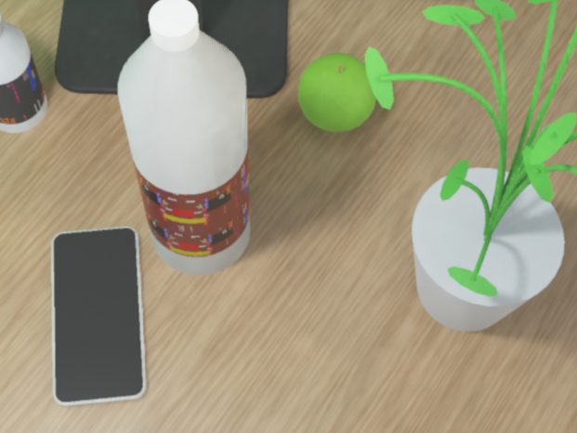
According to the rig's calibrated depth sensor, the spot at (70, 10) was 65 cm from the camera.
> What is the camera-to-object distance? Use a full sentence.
The camera sees the spot at (70, 10) at a depth of 65 cm.
